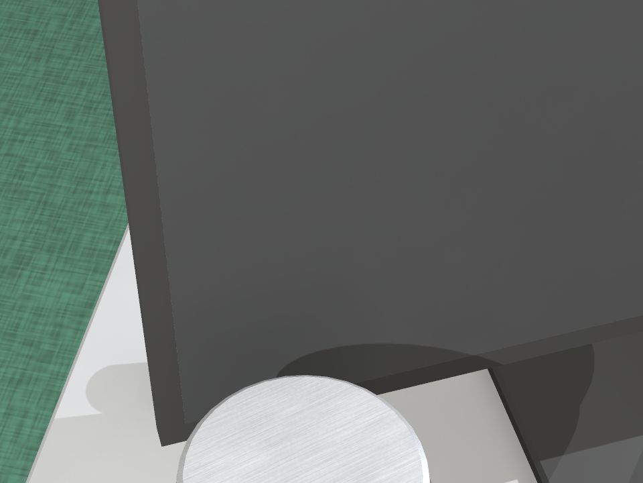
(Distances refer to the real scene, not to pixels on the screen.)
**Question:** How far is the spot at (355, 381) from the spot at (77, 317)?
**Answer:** Roughly 1366 mm

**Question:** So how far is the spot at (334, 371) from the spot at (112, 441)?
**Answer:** Roughly 145 mm

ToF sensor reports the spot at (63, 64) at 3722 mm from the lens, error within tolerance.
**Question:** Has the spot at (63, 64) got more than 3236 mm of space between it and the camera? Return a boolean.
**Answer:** True

